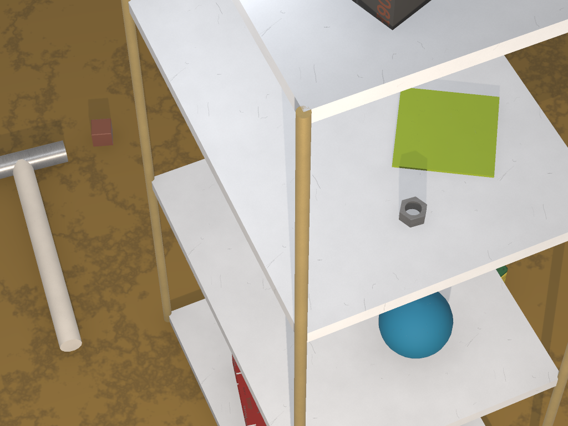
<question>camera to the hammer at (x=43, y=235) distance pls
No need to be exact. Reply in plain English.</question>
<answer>Its depth is about 68 in.</answer>
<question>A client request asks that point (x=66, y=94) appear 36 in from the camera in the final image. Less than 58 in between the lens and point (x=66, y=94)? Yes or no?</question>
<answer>no</answer>
